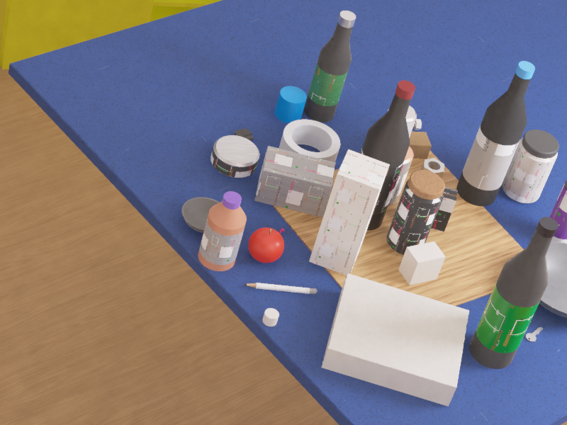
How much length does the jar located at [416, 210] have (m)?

Approx. 0.16 m

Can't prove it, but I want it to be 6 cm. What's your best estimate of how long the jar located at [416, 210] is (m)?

Approx. 0.16 m

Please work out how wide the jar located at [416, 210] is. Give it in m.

Approx. 0.07 m

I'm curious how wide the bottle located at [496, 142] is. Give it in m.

Approx. 0.07 m

